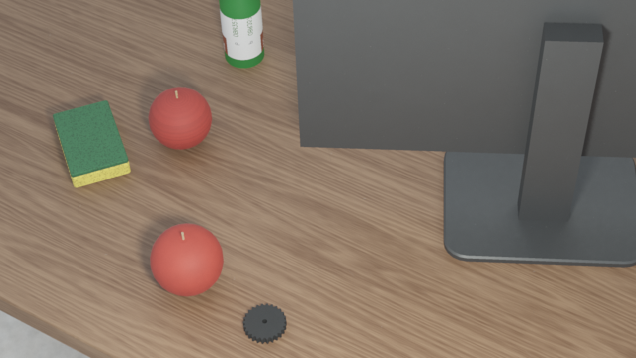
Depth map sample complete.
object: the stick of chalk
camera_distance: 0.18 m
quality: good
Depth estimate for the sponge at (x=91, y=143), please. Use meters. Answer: Approximately 1.49 m
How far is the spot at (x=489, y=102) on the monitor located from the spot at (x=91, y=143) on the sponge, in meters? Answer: Approximately 0.47 m
